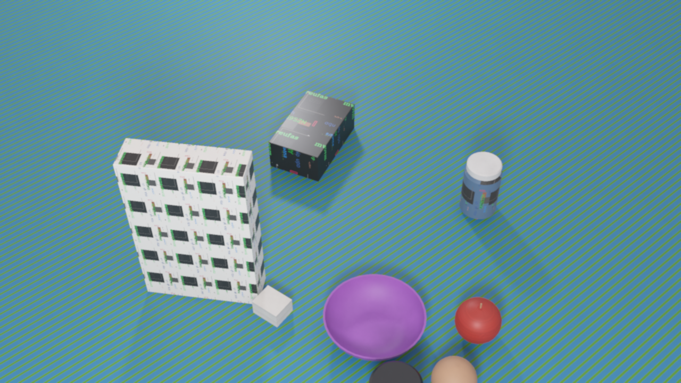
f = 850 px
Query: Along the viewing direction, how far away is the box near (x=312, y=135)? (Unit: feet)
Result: 5.1 feet.
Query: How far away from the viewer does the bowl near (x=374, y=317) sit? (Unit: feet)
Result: 4.4 feet.
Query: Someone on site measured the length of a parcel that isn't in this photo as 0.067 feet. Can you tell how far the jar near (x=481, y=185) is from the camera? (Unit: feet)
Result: 4.7 feet.
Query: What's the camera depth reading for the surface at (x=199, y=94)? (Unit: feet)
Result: 5.7 feet.
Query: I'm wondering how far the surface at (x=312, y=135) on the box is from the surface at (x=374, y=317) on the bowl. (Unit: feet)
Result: 1.3 feet.
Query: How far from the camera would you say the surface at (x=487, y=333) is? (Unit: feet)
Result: 4.2 feet.
